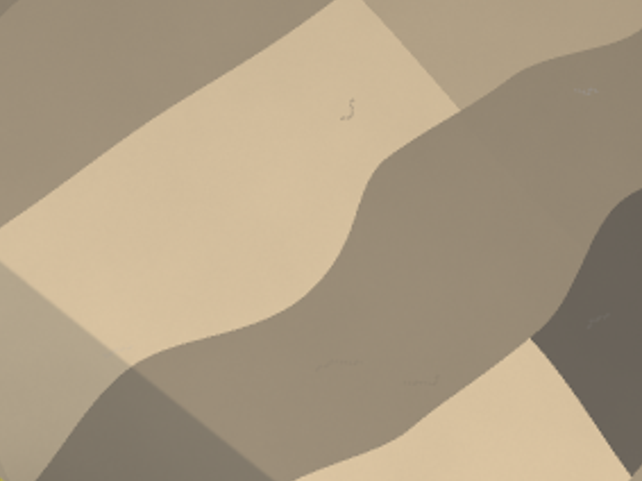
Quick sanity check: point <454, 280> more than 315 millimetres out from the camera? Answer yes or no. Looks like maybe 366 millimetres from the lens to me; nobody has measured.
no
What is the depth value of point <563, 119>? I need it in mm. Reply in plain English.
289 millimetres.
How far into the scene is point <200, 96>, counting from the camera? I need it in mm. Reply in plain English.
The camera is 270 millimetres from point <200, 96>.
